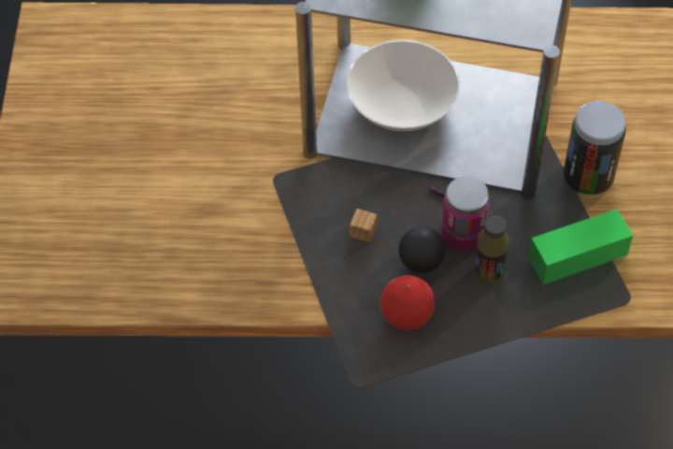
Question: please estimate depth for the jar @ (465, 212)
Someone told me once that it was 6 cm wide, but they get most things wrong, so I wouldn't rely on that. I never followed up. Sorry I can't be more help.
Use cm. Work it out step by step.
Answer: True size ≈ 6.1 cm
Edges: (443, 211), (487, 216)
Size in the image = √((487 - 443)² + (216 - 211)²) = 44 px
Focal length ≈ 1460 px
Depth = focal length · true size / size in the image = 1460 · 6.1 / 44 = 202.4 cm
